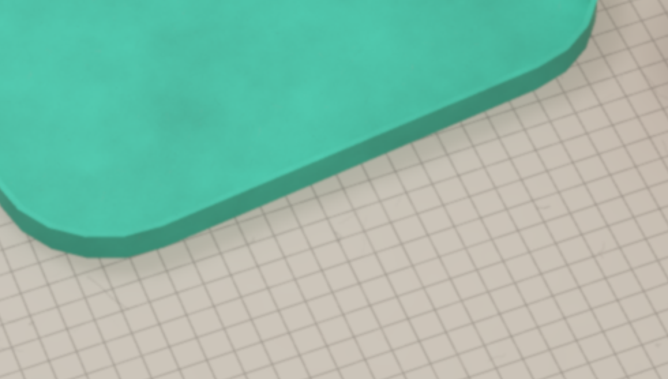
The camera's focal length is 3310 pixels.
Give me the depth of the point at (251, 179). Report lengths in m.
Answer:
1.5 m
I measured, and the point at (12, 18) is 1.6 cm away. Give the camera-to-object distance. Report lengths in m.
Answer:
Roughly 1.6 m. The 1.6 cm figure must have the wrong number or unit.
